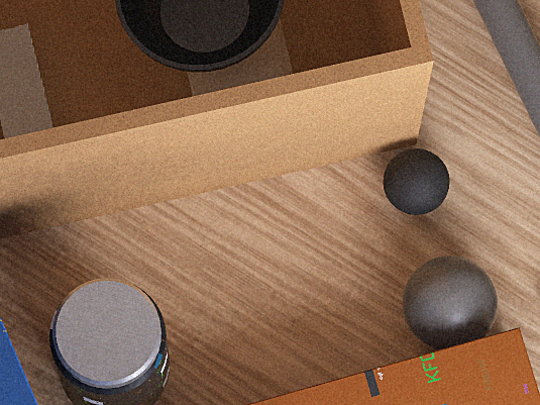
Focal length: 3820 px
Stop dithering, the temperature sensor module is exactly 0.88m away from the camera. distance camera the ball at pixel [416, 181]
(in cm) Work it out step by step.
Physical span ≈ 3.9 cm
Opposite edges: (393, 158), (439, 204)
Apparent span = √((439 - 393)² + (204 - 158)²) = 65 px
Distance = focal length × physical span / apparent span = 3820 × 3.9 / 65 = 229.2 cm
